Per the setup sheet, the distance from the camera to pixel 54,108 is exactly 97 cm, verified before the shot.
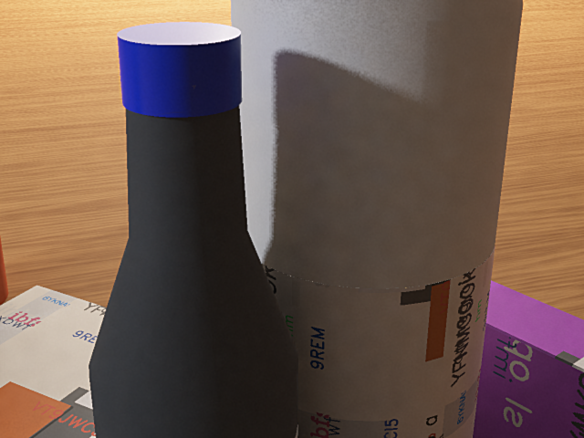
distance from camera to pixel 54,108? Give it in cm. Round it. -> It's 97 cm away.
